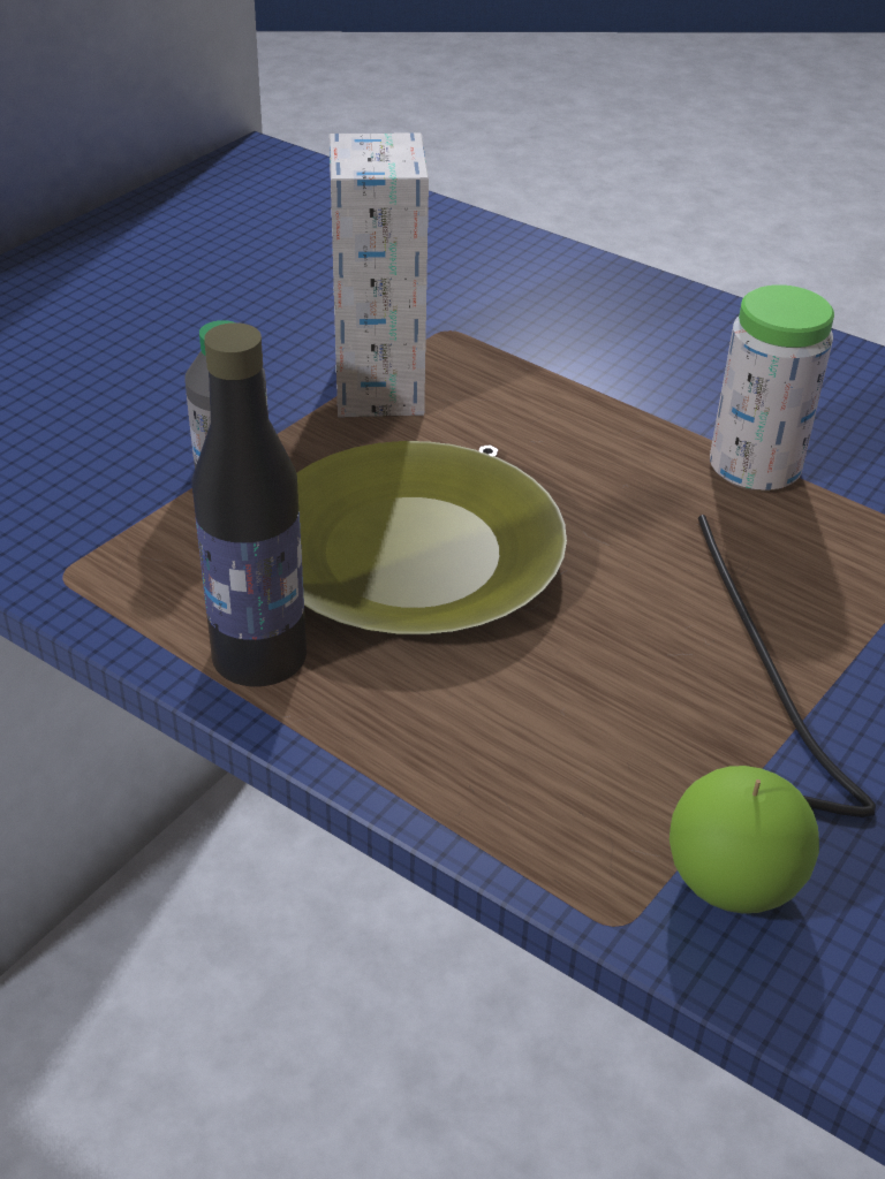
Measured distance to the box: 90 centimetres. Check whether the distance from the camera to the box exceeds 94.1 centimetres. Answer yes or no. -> no
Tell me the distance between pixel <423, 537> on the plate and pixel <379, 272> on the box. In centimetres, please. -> 17.4 centimetres
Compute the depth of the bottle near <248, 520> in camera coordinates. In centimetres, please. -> 69.9 centimetres
